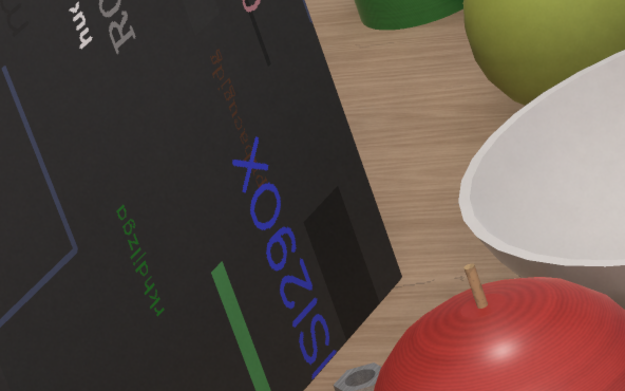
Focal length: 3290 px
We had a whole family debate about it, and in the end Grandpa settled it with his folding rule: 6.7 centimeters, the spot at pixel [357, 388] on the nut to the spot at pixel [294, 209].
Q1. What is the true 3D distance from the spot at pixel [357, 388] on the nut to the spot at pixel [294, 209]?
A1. You said it's 6.7 centimeters.

